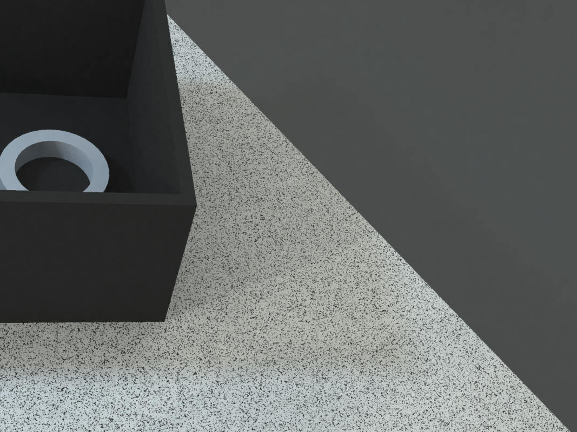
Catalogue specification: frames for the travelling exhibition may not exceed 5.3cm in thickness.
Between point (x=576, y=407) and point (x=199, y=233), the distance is 107.5cm.
